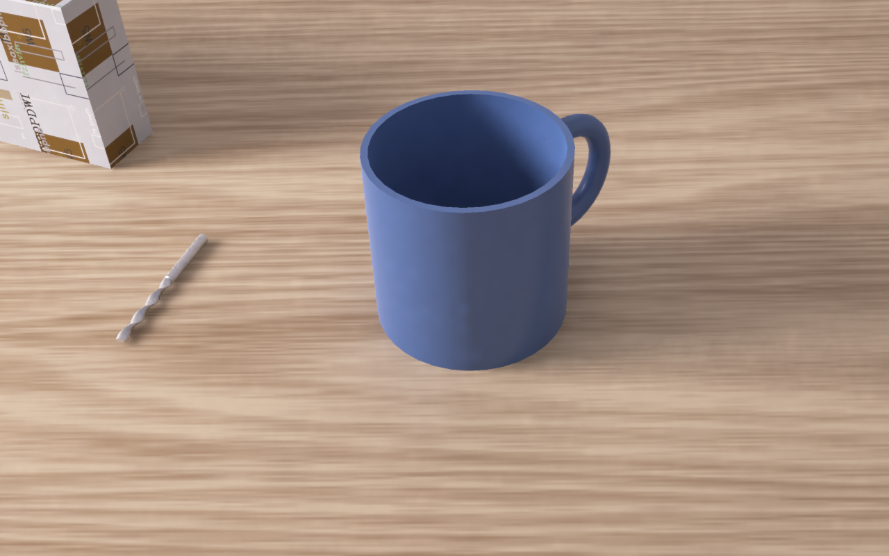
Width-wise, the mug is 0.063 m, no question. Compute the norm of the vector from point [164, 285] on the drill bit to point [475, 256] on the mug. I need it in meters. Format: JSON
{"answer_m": 0.12}
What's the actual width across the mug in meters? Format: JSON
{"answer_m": 0.063}
